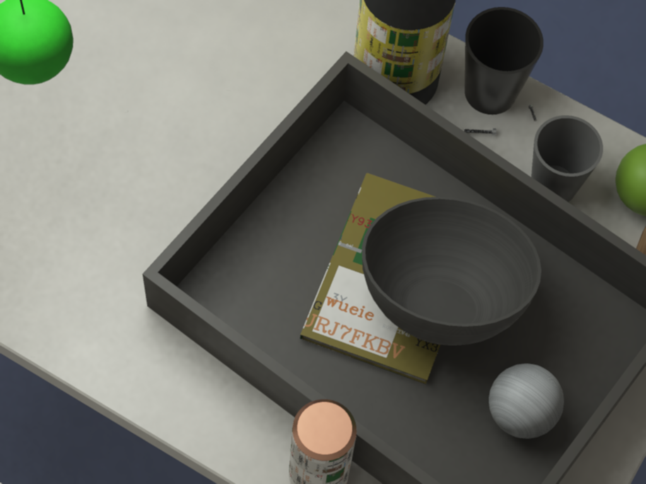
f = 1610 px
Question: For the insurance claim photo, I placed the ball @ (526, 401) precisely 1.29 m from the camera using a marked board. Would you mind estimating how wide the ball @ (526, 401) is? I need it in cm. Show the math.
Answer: Distance from the camera ≈ 129.0 cm (as stated)
Edges: (489, 401), (563, 401)
Apparent size = 563 − 489 = 74 px
True size = distance from the camera × apparent size ÷ focal length = 129.0 × 74 ÷ 1610 = 5.9 cm
